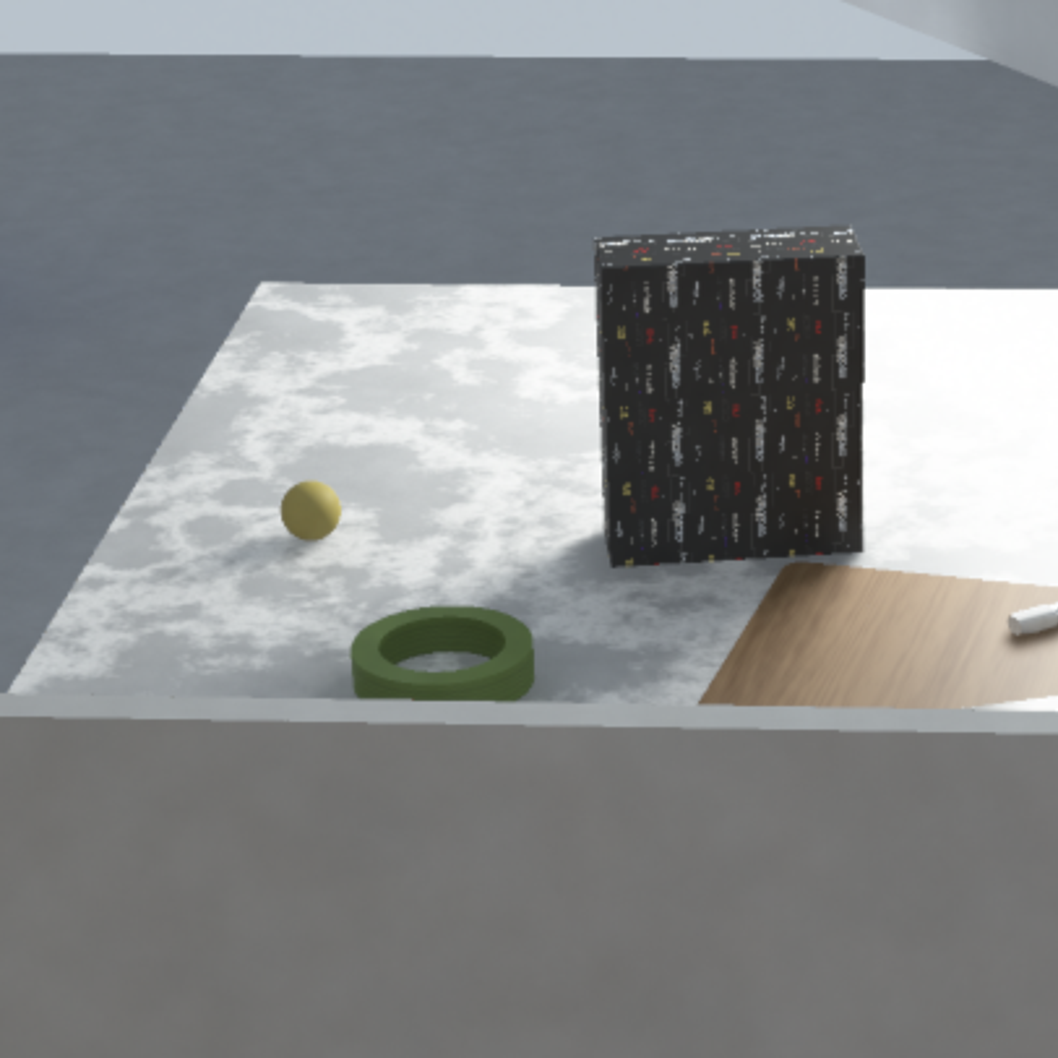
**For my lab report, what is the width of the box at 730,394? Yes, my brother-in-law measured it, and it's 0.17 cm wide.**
It looks closer to 0.17 m, so I'd double-check that 0.17 cm.

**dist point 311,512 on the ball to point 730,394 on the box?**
Close to 0.29 m.

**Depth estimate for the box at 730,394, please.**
I'd say 1.99 m.

